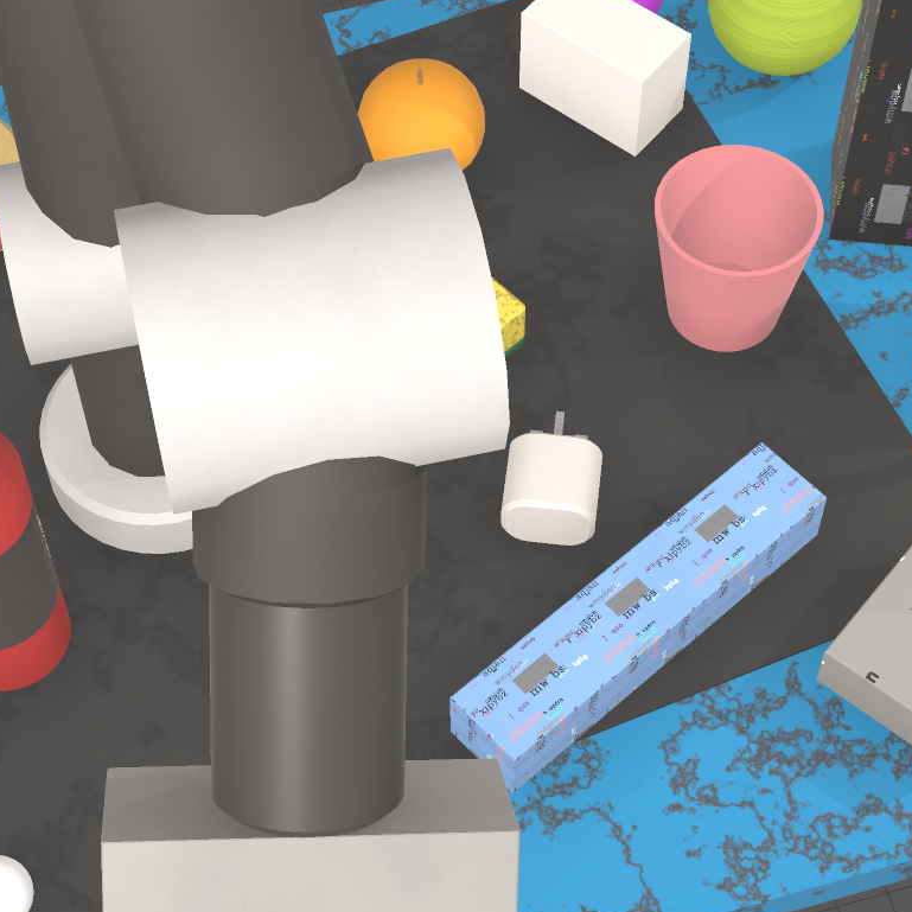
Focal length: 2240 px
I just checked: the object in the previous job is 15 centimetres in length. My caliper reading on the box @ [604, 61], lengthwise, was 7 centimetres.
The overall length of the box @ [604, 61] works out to 7 centimetres.
